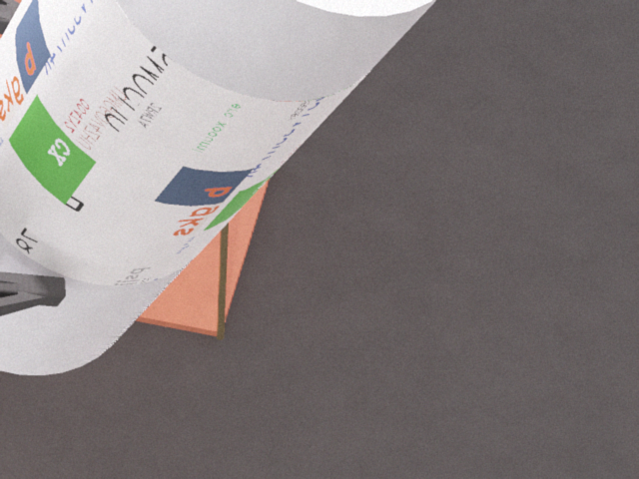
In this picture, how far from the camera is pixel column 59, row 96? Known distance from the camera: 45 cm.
45 cm.
